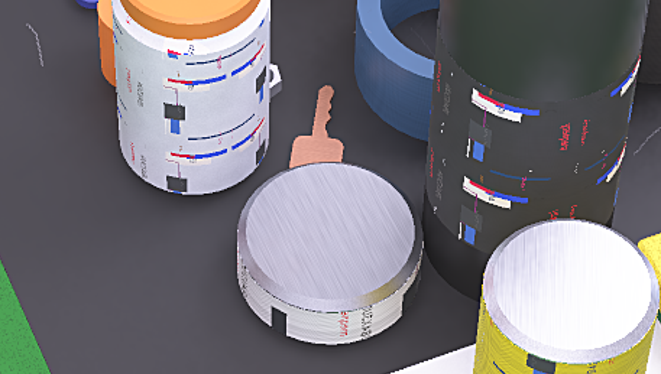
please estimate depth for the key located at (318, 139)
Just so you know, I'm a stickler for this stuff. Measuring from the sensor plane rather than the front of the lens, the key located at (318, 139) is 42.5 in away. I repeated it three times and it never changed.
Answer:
It's 42.5 in, as stated.
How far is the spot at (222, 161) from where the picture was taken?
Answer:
It's 41.3 in away.
